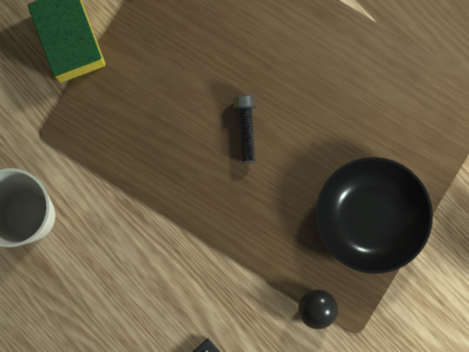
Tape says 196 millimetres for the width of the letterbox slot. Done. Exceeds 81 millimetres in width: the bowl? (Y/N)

Y

